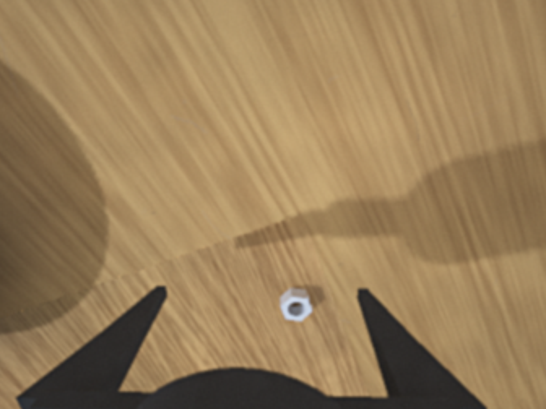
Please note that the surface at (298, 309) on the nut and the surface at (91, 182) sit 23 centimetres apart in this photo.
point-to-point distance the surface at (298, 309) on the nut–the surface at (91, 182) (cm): 23
